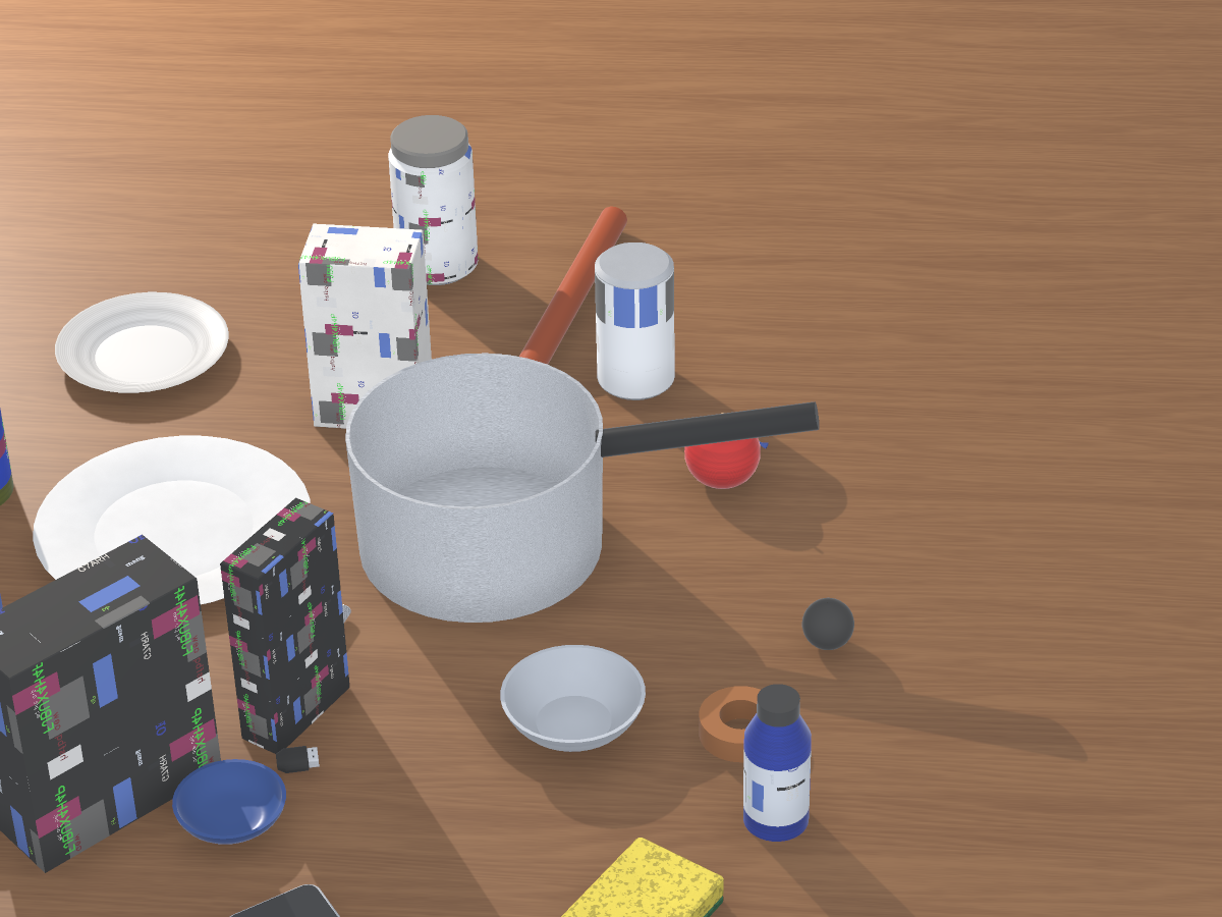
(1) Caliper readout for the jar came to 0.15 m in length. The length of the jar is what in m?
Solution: The overall length of the jar works out to 0.15 m.
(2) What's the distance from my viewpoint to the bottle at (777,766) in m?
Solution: Along the camera's viewing axis, the bottle at (777,766) is 2.11 m out.
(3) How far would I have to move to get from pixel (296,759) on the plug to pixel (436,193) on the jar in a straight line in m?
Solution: The 3D distance between pixel (296,759) on the plug and pixel (436,193) on the jar comes to 0.63 m.
